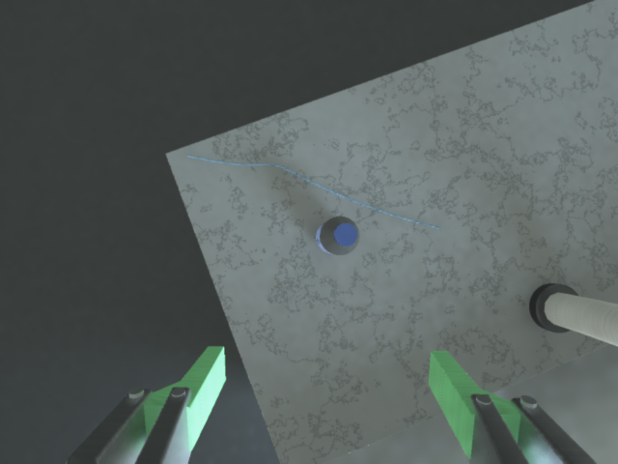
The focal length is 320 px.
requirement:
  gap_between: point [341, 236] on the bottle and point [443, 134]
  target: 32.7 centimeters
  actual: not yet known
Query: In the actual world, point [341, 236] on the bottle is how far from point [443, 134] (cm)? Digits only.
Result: 35.2
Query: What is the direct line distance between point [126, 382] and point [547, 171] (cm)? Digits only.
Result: 150.1
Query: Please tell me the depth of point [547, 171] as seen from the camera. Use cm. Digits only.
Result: 62.5
